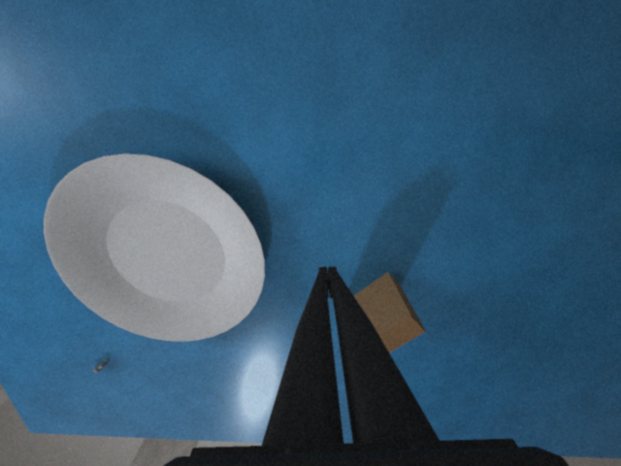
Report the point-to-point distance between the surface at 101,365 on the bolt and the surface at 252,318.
0.244 m
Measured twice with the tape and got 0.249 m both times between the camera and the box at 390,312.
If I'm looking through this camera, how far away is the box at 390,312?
0.249 m
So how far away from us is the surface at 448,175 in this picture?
0.25 m
